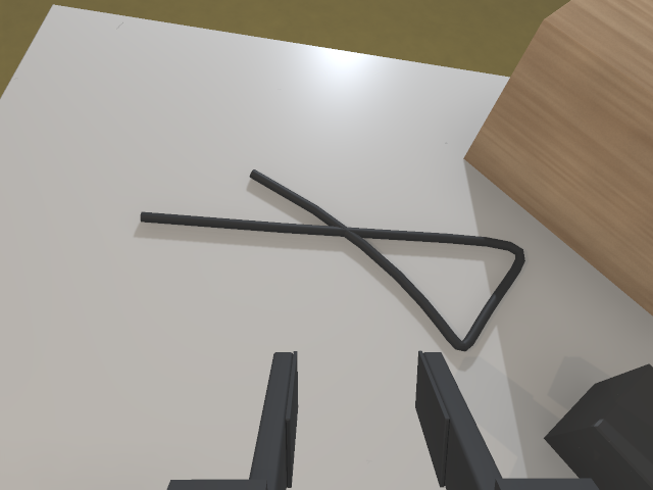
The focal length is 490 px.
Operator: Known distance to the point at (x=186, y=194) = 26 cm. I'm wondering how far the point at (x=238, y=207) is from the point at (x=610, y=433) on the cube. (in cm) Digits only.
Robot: 19.4
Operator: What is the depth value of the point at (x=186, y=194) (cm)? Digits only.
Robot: 26
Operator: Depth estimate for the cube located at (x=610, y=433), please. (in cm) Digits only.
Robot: 18.6
